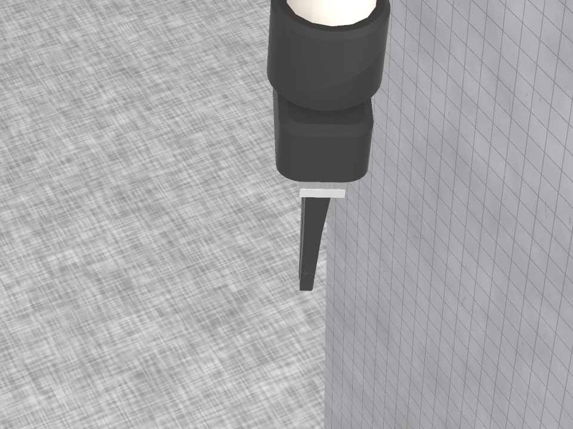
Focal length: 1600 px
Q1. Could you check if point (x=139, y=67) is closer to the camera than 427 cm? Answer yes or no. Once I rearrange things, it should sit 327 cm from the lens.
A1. Yes

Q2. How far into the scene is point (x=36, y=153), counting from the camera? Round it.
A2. Roughly 261 cm

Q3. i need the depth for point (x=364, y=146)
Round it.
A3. Roughly 81 cm

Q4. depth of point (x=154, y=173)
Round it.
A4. Roughly 258 cm

